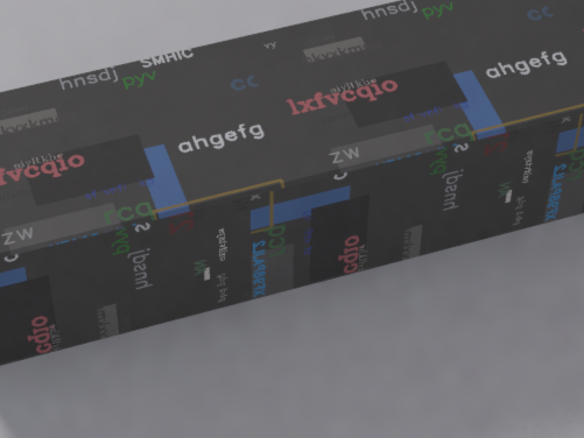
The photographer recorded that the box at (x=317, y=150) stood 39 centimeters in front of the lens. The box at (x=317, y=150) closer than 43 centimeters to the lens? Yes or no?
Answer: Yes.
